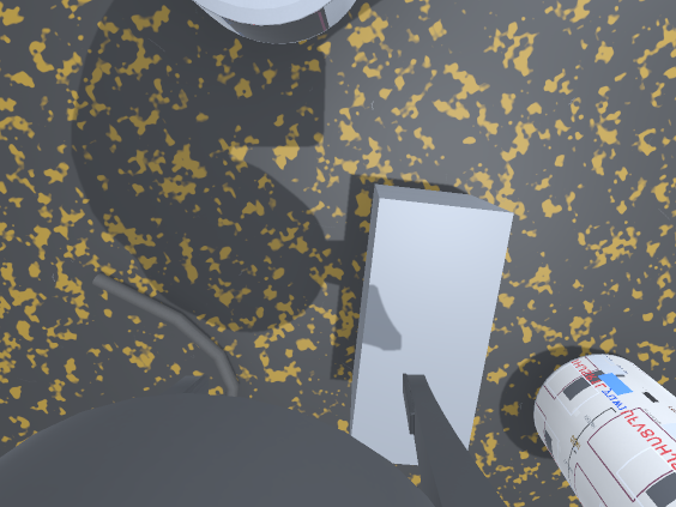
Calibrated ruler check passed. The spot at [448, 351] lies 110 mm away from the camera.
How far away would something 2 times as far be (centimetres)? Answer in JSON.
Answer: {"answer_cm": 22}
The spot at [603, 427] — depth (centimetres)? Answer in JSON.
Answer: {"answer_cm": 12.1}
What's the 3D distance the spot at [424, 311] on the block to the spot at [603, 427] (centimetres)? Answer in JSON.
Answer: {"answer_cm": 7.5}
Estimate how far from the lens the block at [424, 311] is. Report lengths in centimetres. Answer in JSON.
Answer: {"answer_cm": 10.7}
